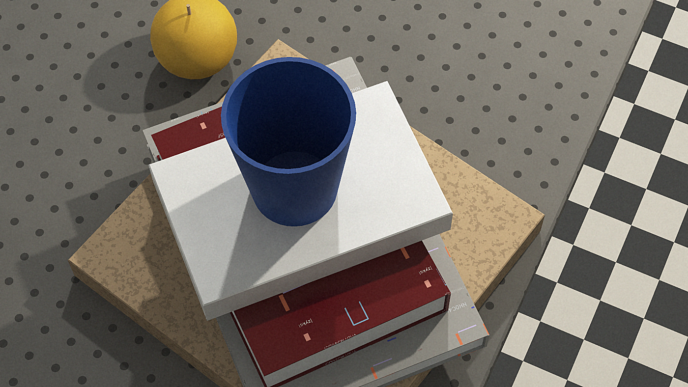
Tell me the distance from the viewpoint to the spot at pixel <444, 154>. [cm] 95.5
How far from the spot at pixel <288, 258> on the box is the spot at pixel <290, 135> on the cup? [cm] 7.7
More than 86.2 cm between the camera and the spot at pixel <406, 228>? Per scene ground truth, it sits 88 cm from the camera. yes
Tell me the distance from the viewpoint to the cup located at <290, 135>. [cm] 88.6
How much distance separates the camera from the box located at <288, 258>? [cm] 87.1
